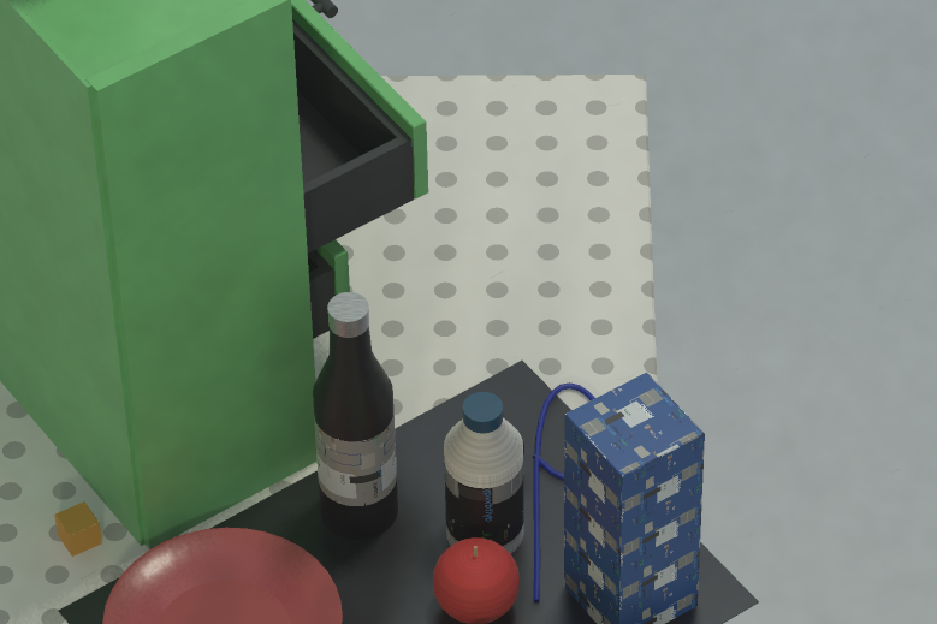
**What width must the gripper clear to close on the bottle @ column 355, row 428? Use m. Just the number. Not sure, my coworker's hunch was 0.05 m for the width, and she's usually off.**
0.06

